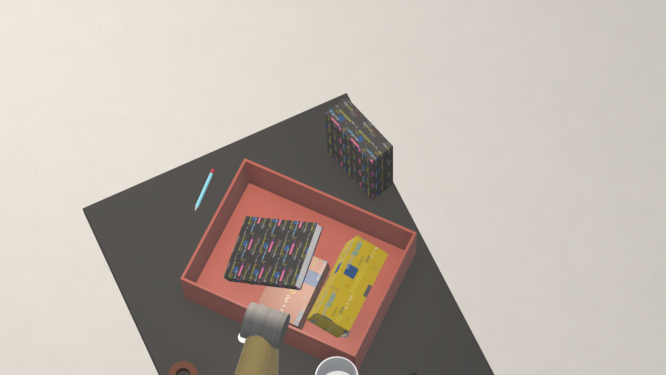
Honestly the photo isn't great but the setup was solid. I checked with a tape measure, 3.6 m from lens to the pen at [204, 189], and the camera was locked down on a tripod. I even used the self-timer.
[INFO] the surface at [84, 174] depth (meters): 4.39
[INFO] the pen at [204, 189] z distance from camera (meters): 3.6
